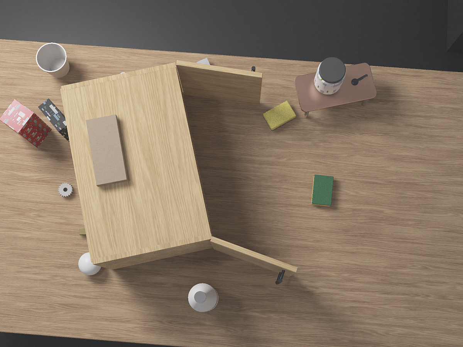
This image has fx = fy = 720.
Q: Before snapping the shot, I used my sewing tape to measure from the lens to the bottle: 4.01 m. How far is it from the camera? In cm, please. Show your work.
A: Distance from the camera = 401.0 cm (given)
No estimate is needed, so the answer is 401.0 cm.
